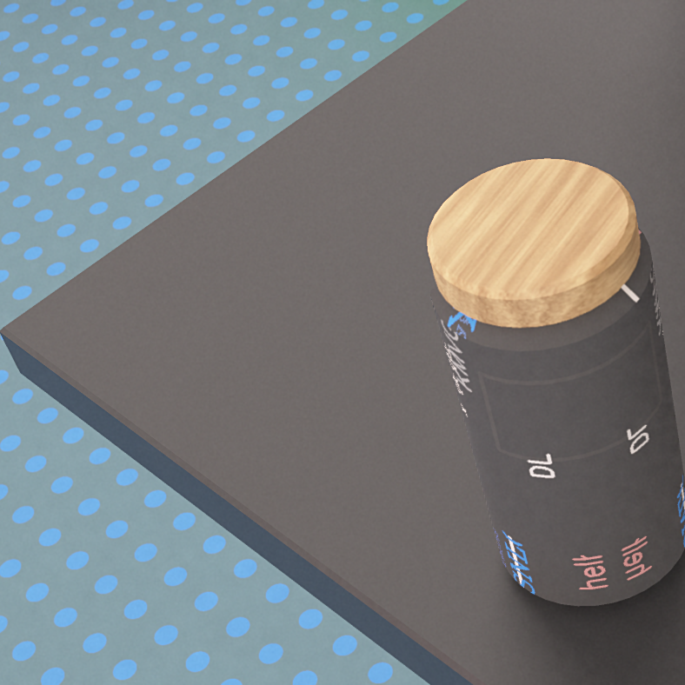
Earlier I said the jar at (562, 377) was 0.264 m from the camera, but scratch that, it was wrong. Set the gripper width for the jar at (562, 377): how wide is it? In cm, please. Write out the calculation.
Distance from the camera ≈ 55.4 cm
Opposite edges: (460, 410), (666, 355)
Apparent size = √((666 - 460)² + (410 - 355)²) = 213 px
Focal length ≈ 1770 px
Physical size = distance from the camera × apparent size / focal length = 55.4 × 213 / 1770 = 6.7 cm
